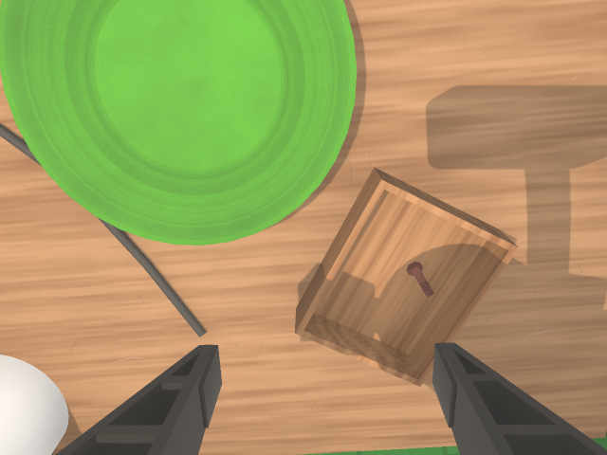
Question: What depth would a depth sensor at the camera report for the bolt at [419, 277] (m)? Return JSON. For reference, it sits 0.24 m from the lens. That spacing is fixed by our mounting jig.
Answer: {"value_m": 0.24}

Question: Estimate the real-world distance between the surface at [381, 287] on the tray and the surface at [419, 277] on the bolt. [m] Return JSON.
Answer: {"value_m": 0.02}

